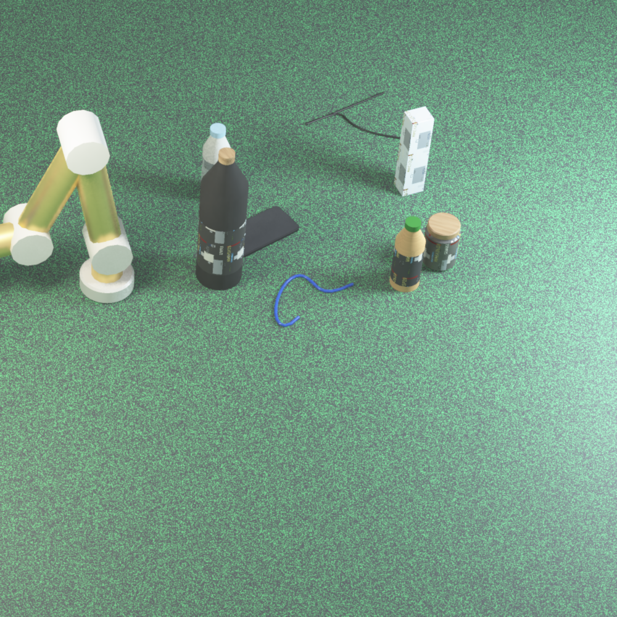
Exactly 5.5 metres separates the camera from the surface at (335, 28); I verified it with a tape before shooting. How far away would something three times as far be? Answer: Going by the figure you gave, it's 16.5 metres.
